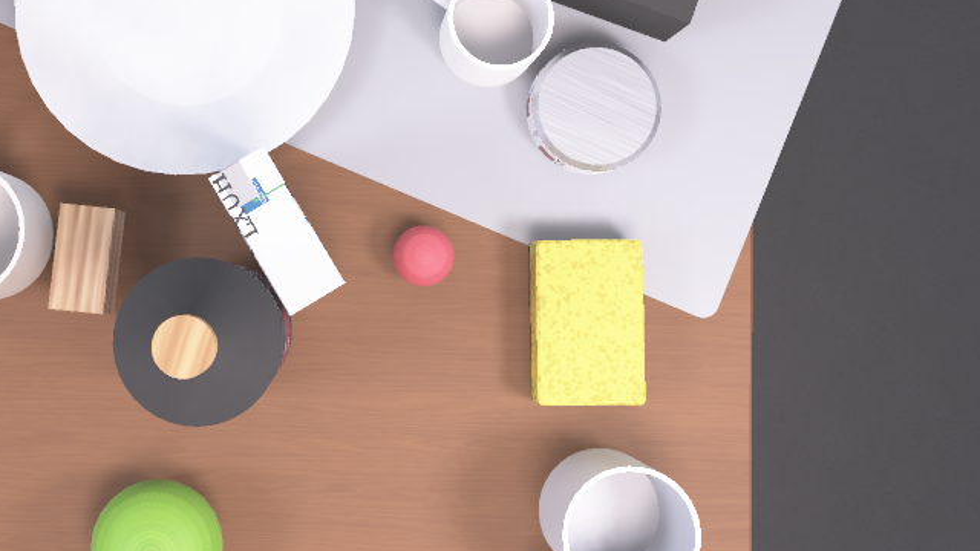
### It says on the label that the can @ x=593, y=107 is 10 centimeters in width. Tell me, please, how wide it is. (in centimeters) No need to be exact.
10 centimeters.

